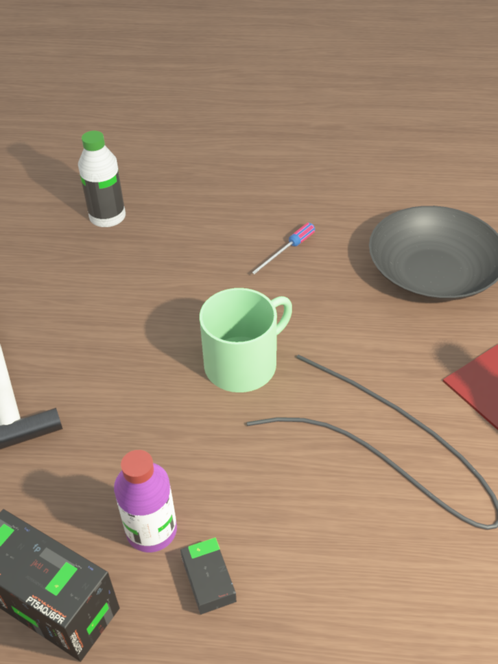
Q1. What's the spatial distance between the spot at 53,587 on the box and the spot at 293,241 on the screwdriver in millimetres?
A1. Around 598 mm.

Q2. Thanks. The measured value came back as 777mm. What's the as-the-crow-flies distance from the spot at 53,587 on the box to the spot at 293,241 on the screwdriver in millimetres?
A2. 777 mm.

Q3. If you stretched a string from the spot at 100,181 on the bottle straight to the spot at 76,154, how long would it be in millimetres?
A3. Around 278 mm.

